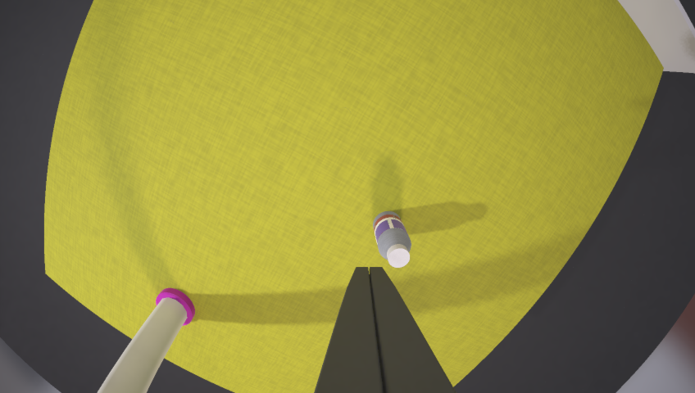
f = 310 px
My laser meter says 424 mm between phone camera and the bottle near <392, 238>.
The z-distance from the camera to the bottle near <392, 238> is 424 mm.
